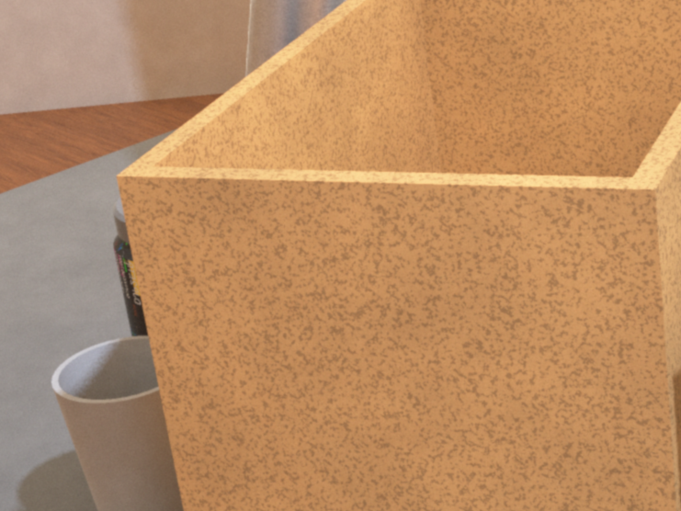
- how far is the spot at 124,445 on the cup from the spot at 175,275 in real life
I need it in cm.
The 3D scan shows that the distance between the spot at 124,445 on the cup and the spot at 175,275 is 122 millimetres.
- Straight line: 12.2 centimetres.
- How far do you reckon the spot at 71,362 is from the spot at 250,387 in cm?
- It comes to 14.1 centimetres.
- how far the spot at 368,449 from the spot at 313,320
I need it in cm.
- I get 4.3 centimetres.
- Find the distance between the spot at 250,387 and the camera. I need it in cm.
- 50.8 centimetres from the camera.
